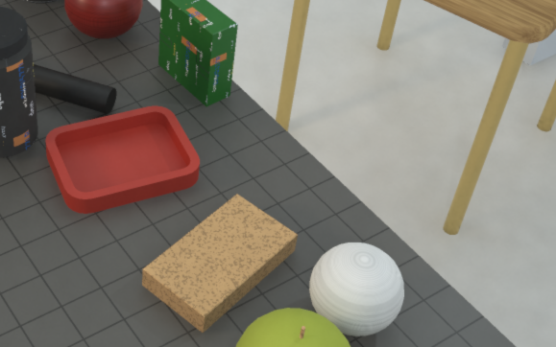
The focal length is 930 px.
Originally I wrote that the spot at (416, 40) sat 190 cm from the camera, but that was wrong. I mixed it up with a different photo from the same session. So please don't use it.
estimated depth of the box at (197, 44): 83 cm
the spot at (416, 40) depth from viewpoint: 215 cm
